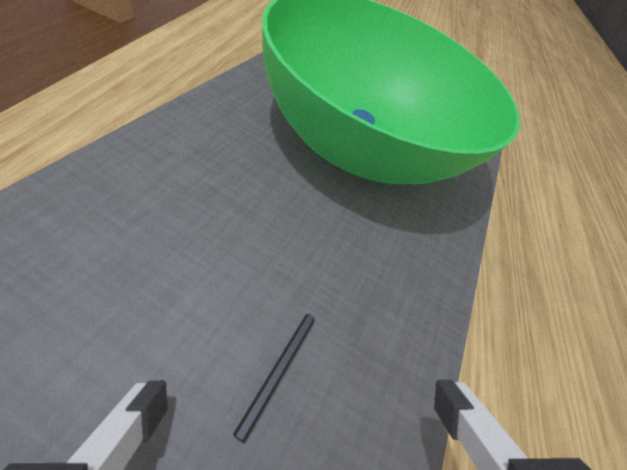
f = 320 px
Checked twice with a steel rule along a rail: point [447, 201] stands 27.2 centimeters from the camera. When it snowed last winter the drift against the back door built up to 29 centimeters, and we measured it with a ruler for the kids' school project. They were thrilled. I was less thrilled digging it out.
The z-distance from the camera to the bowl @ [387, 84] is 31.4 centimeters.
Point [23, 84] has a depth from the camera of 136.8 centimeters.
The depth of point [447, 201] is 27.2 centimeters.
